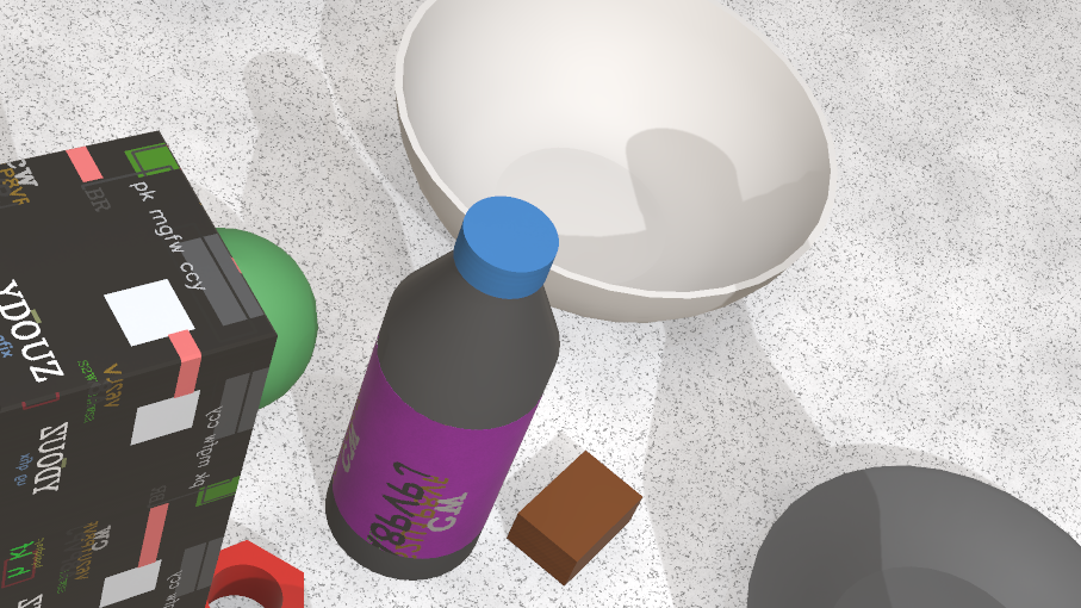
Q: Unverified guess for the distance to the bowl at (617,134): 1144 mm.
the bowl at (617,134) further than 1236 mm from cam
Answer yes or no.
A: no
